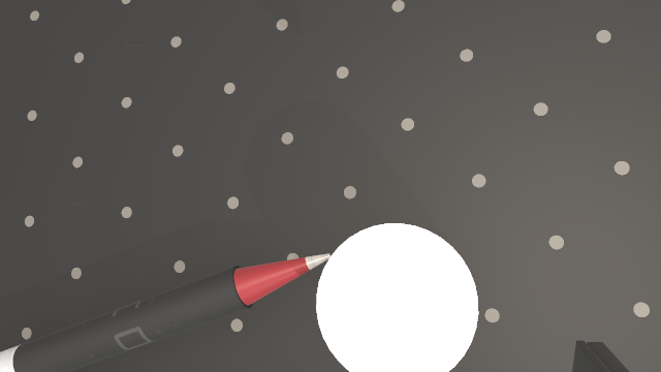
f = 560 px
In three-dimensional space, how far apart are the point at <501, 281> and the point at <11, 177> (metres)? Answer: That's roughly 0.174 metres.
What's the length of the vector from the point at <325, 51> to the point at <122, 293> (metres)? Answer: Just about 0.105 metres.
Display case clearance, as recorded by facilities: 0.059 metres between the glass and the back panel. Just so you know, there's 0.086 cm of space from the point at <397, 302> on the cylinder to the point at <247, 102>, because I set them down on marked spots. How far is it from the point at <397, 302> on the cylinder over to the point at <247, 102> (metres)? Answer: About 0.086 metres, going by the photo. Is 0.086 cm a typo?
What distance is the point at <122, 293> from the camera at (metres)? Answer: That's 0.189 metres.
